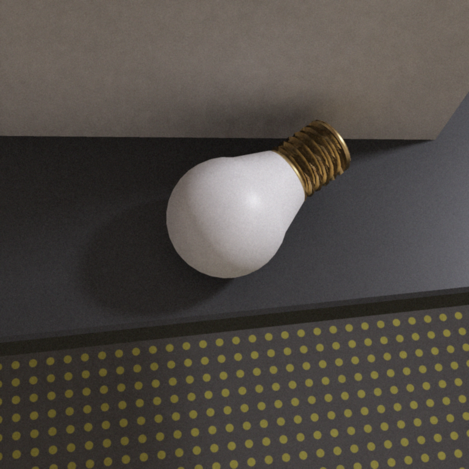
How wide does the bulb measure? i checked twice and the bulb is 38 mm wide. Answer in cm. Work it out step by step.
Real span ≈ 3.8 cm (given)
So the width is 3.8 cm.
